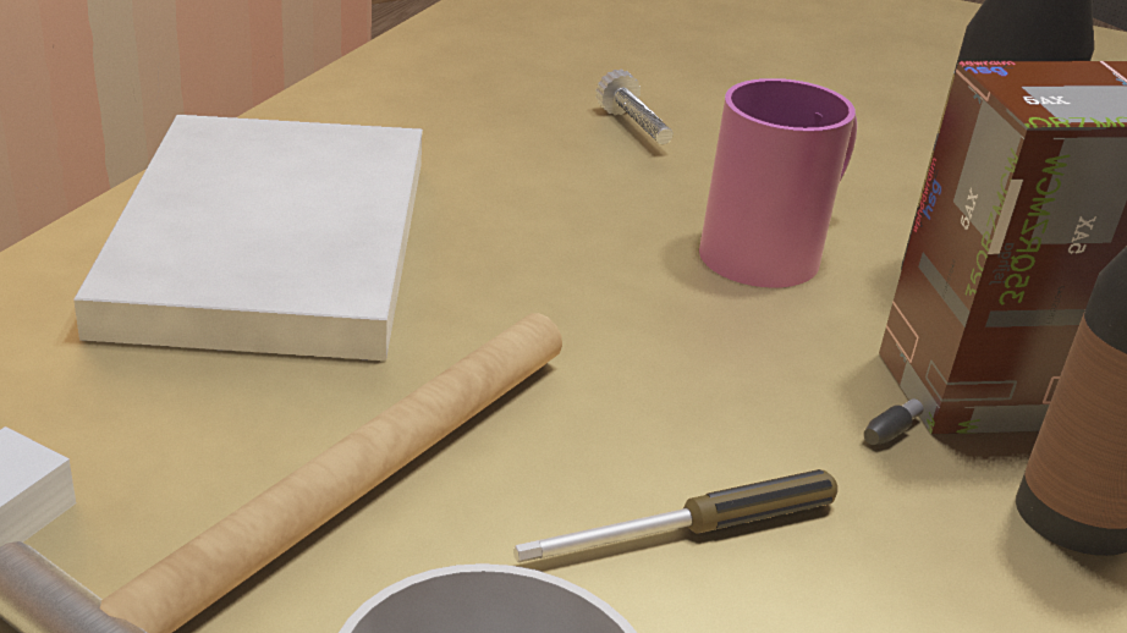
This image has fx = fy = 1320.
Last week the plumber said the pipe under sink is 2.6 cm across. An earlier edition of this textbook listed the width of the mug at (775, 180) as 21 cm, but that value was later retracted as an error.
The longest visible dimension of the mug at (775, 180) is 11.4 cm.
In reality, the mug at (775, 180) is 6.4 cm wide.
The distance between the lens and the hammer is 50.3 cm.
